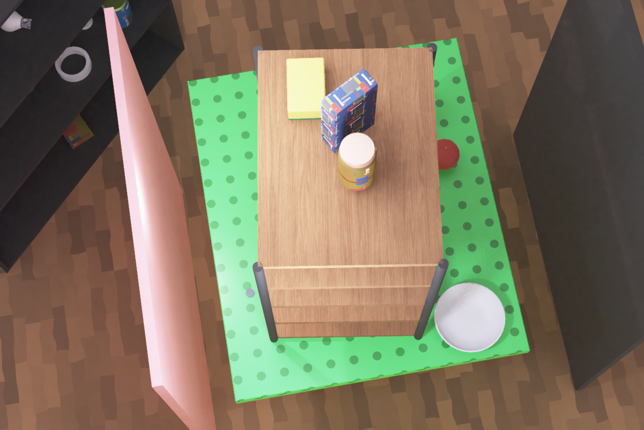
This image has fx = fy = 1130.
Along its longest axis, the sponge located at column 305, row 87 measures 0.1 m.
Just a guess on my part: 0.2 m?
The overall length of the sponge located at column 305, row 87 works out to 0.1 m.
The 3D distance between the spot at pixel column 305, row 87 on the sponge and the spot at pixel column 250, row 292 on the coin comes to 0.7 m.
